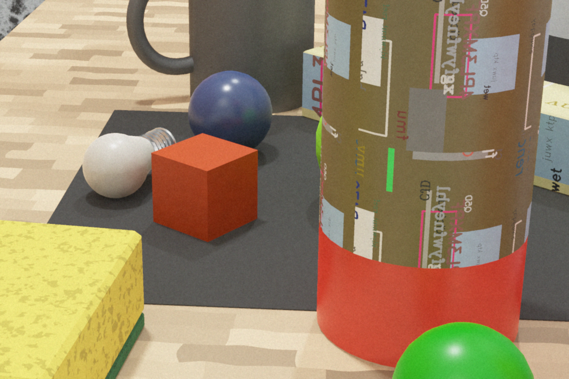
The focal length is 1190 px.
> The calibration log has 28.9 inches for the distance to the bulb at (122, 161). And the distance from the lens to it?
28.9 inches
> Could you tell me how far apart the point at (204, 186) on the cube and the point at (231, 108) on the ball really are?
4.8 inches
